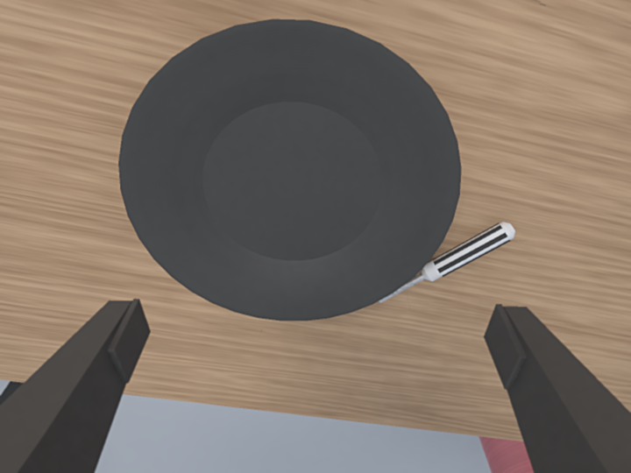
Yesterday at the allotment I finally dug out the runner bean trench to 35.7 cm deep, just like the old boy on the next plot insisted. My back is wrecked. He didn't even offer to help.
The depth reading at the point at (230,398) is 34.6 cm.
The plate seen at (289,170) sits 22.1 cm from the camera.
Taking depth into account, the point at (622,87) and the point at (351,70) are 13.7 cm apart.
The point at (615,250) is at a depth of 26.2 cm.
